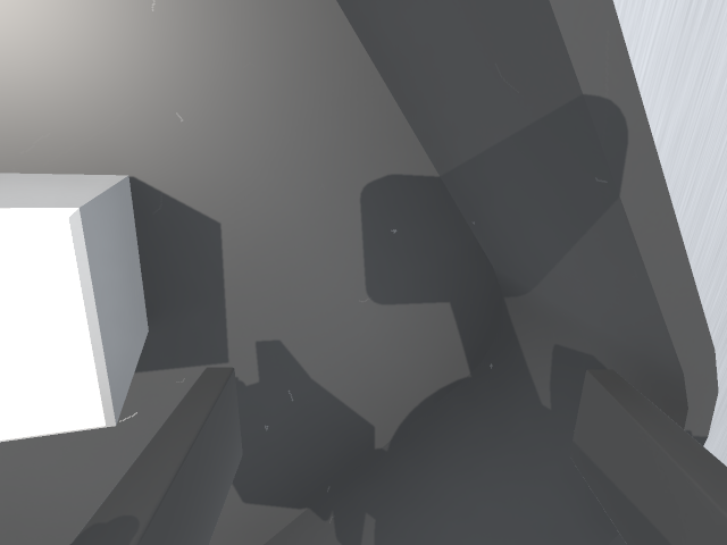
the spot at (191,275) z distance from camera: 9.8 centimeters
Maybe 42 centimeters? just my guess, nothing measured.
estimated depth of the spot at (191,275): 9.8 centimeters
